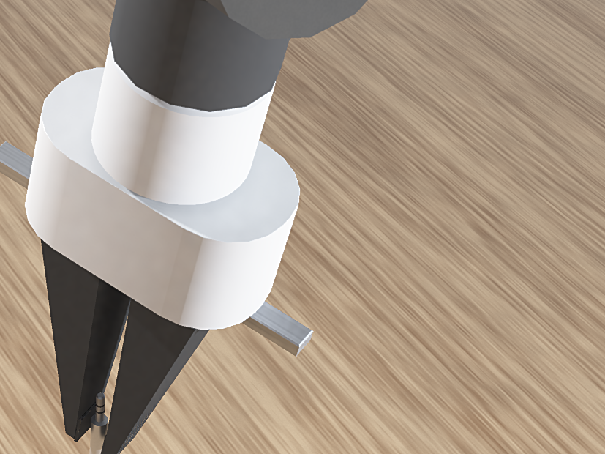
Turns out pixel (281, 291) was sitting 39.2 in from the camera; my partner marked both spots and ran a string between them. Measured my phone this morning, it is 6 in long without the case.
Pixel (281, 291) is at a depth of 39.2 in.
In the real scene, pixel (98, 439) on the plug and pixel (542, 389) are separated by 17.4 in, point to point.
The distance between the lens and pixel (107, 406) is 33.7 in.
